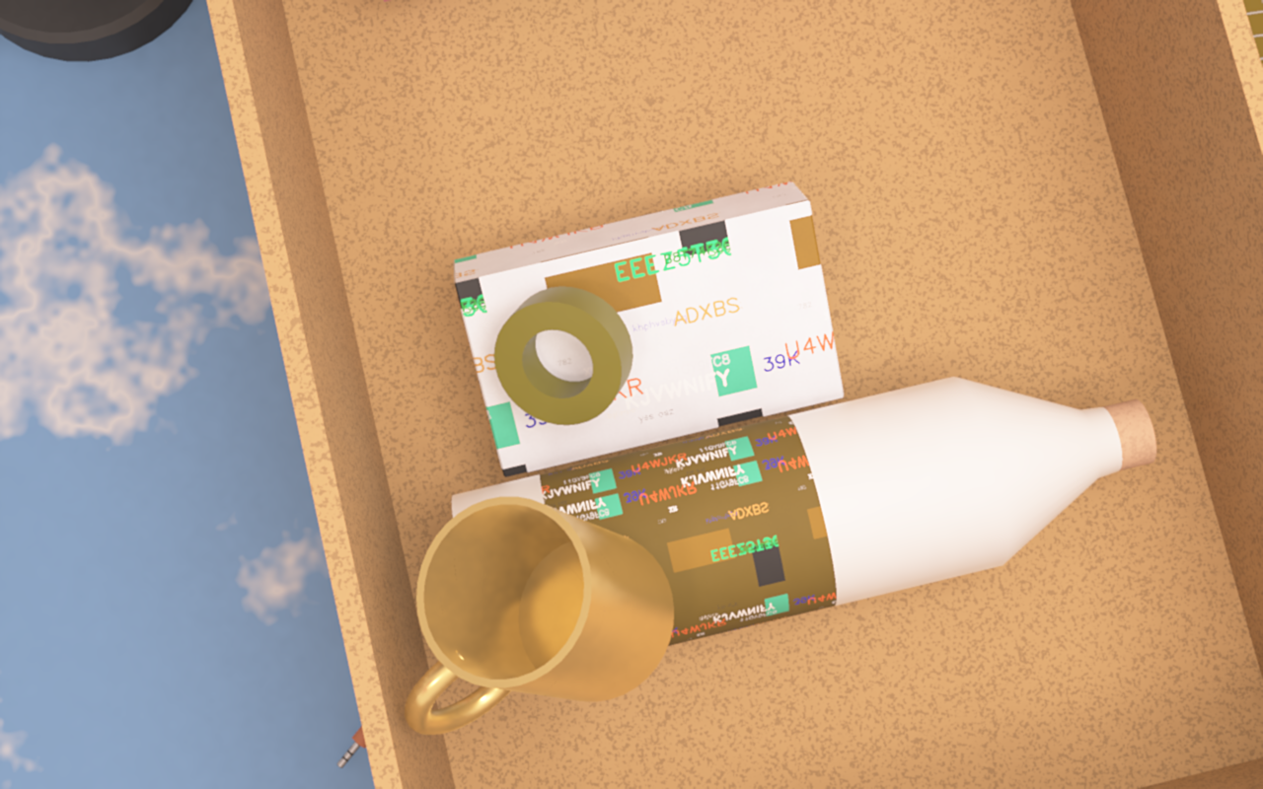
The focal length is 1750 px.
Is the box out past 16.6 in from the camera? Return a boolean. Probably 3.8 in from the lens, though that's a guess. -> True
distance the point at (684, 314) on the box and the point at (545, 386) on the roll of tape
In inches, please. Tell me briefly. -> The distance is about 2.8 in.
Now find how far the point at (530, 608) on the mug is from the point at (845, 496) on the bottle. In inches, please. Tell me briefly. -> I'd say 5.6 in.
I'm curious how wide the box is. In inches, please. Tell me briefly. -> About 4 in.
